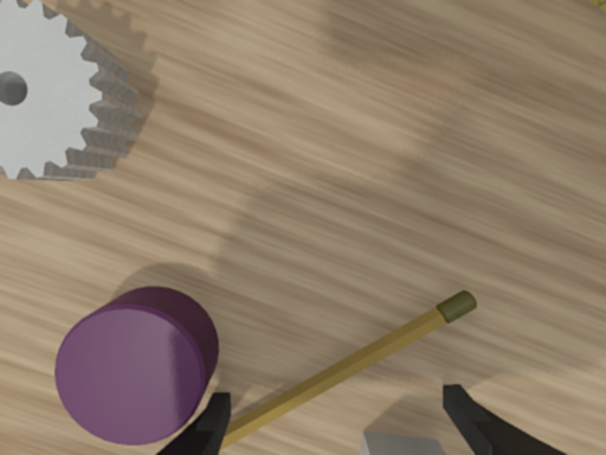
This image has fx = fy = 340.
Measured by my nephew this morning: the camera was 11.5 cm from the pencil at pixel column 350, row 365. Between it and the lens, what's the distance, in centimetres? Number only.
11.5
